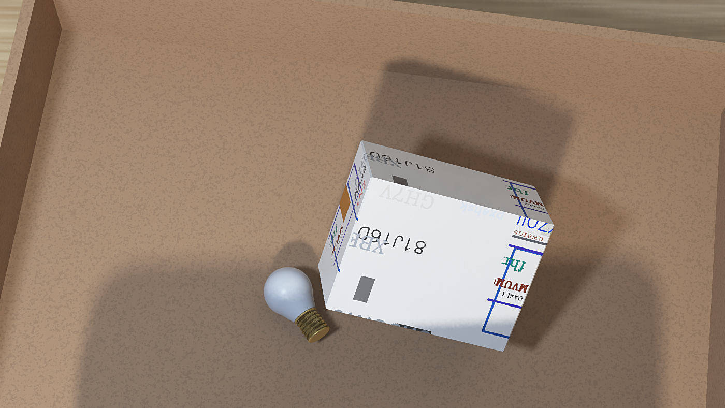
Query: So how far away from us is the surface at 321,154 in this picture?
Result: 93.5 centimetres
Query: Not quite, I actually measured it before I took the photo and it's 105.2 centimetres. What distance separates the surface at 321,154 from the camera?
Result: 105.2 centimetres
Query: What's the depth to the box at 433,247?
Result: 93.2 centimetres
